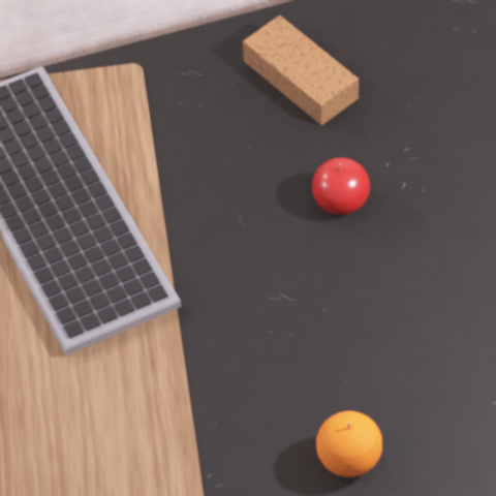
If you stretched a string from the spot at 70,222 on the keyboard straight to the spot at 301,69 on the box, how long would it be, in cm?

31 centimetres

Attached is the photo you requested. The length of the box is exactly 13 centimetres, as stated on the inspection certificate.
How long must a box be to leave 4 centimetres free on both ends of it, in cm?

21 centimetres

